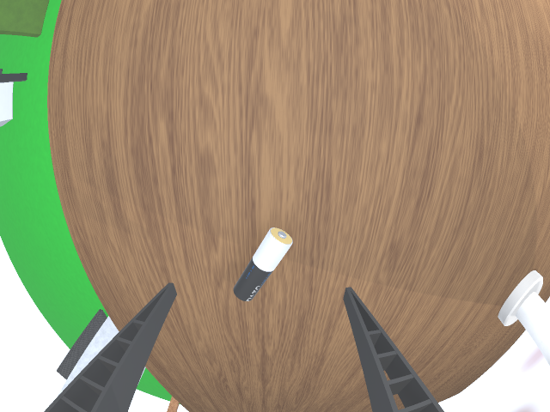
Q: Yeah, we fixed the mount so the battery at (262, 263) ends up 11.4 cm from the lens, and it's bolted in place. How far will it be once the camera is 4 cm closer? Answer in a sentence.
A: That would be 7.4 cm.
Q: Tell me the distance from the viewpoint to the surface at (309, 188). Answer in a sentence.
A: The camera is 11.2 cm from the surface at (309, 188).
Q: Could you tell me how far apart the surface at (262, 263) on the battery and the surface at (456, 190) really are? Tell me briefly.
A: 13 cm
